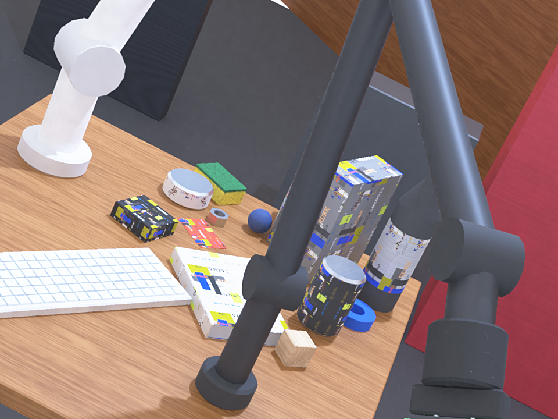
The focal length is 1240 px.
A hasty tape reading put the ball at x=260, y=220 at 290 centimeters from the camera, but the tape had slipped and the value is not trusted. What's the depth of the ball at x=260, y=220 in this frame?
roughly 212.6 centimeters

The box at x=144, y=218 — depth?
roughly 197.4 centimeters

